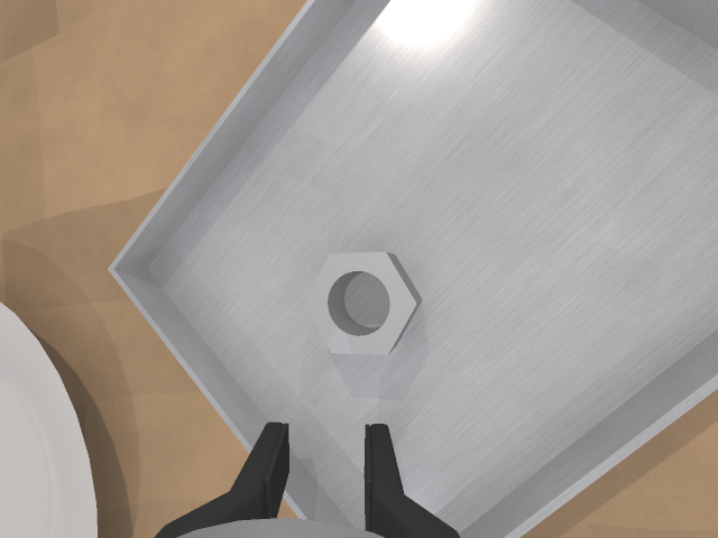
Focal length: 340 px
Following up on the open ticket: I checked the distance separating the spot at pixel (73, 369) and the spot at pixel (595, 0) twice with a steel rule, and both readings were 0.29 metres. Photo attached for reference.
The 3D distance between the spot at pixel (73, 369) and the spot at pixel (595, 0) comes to 0.29 metres.
